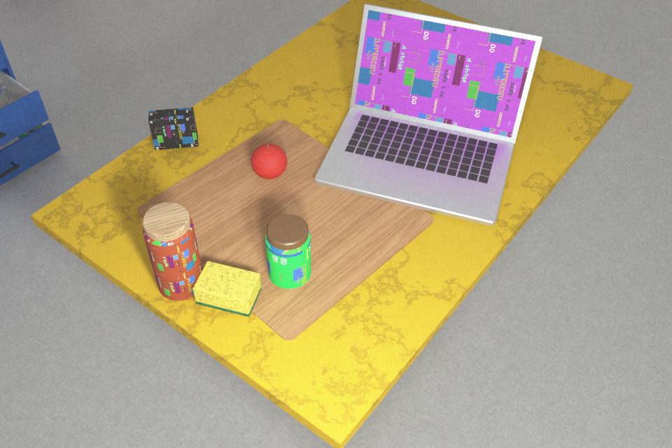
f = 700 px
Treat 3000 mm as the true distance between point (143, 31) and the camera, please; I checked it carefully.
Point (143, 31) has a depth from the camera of 3000 mm.
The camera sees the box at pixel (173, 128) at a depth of 1281 mm.
